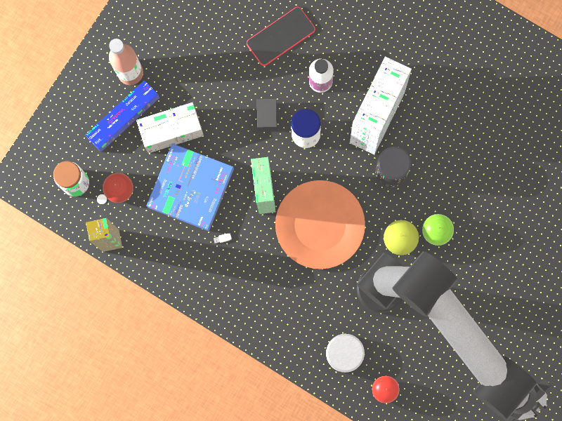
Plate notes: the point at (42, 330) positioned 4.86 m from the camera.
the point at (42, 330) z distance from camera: 4.86 m.
